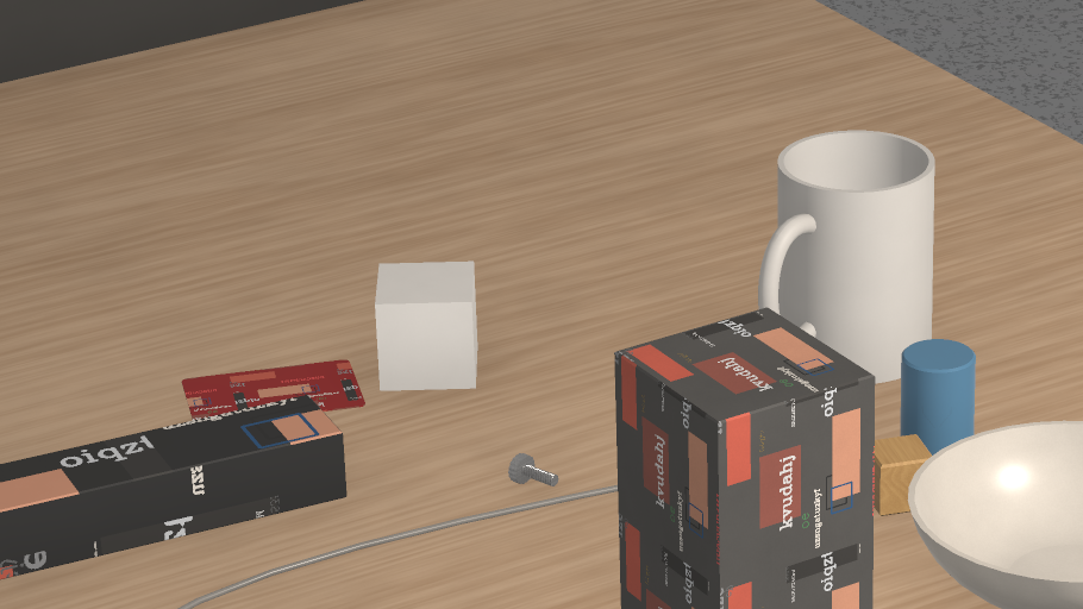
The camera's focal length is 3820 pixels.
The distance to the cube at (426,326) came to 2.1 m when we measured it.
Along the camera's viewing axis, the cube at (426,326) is 2.1 m out.
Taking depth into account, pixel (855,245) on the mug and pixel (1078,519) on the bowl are 0.2 m apart.
